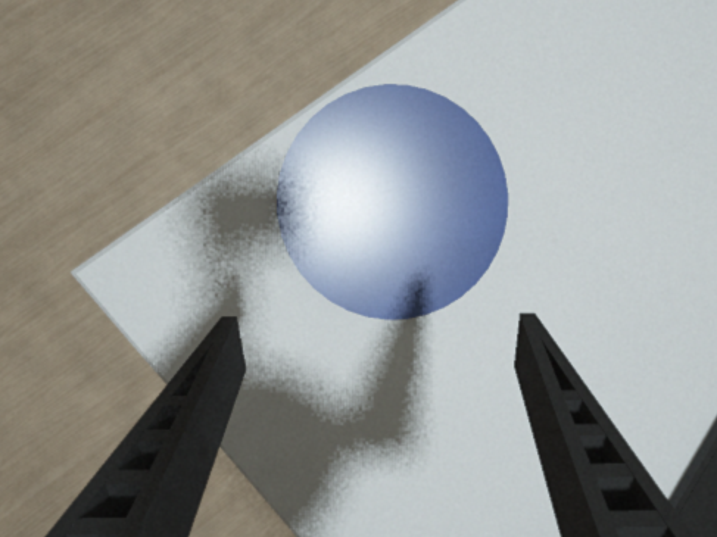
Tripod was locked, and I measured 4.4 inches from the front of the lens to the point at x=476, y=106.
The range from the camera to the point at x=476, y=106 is 4.4 inches.
